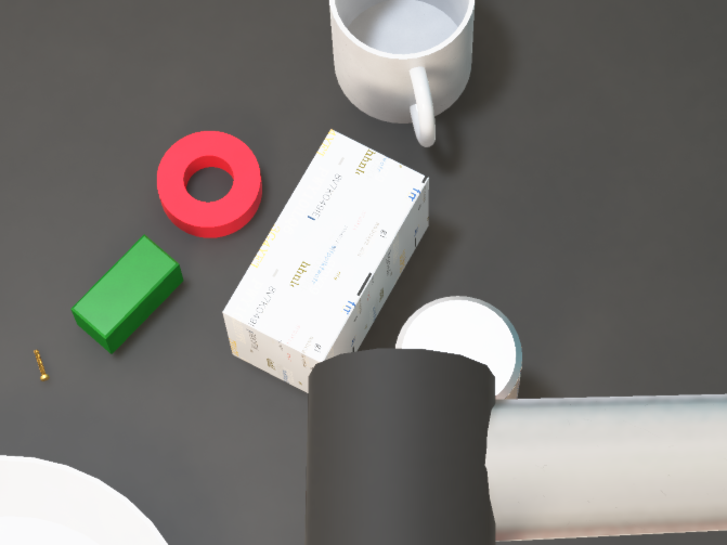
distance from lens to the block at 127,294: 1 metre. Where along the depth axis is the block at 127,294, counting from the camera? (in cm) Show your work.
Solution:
Depth ≈ 100.0 cm (from the question)
Answer: 100.0 cm
